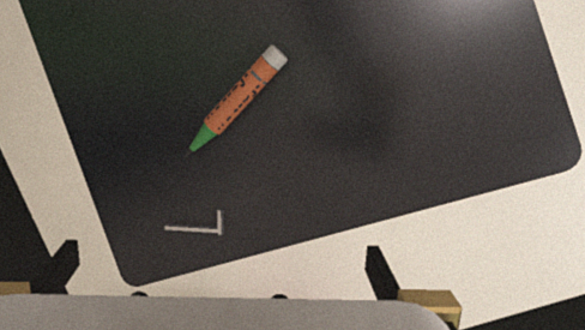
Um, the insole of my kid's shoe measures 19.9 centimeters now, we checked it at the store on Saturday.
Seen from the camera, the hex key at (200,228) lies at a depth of 39.1 centimeters.
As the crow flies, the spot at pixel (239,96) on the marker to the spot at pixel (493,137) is 18.5 centimeters.
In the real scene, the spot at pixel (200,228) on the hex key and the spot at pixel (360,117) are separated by 16 centimeters, point to point.
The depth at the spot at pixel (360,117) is 35.6 centimeters.
